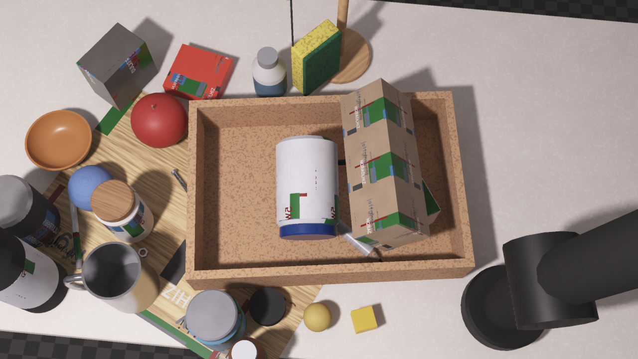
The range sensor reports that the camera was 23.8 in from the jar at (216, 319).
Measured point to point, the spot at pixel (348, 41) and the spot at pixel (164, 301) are 14.7 in apart.
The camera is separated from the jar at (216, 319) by 23.8 in.
